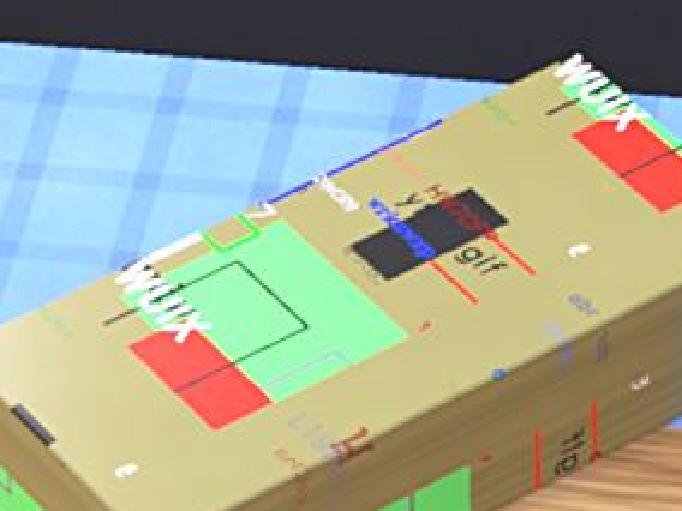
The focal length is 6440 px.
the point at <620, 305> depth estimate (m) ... 1.51
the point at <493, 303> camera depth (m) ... 1.51
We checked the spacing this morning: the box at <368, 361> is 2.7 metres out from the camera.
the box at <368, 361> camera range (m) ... 2.7
